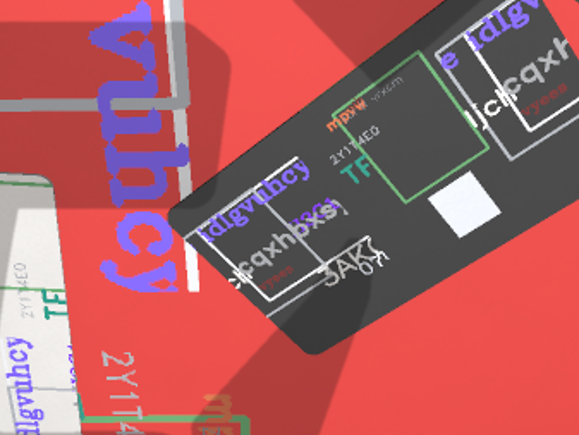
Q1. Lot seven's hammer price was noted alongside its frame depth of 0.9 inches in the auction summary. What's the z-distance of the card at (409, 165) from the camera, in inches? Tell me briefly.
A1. 6.2 inches, roughly.

